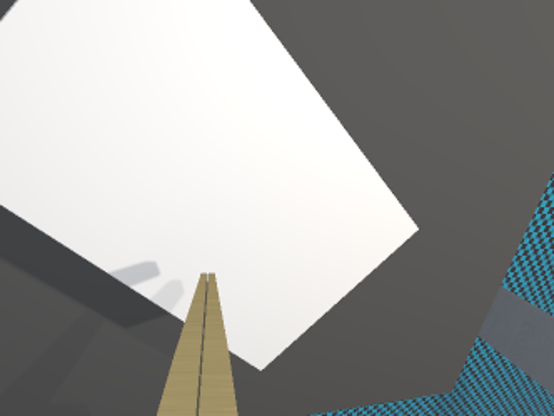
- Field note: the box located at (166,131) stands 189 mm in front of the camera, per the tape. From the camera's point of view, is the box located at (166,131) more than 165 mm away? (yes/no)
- yes
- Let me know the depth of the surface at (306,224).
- about 253 mm
